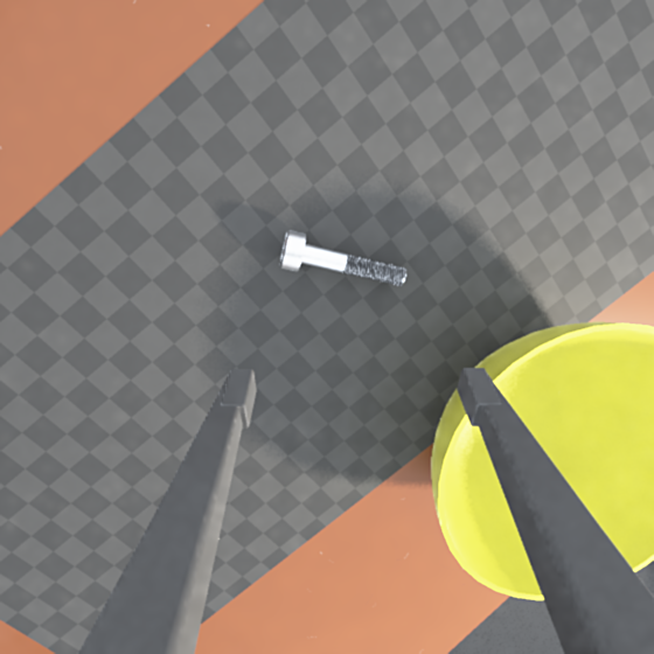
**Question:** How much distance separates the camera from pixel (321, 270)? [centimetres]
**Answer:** 24.9 centimeters

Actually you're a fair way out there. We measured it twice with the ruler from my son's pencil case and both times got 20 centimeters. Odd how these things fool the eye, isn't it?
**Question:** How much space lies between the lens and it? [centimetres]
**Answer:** 20 centimeters

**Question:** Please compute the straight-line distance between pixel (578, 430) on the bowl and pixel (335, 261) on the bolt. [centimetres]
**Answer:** 18.5 centimeters

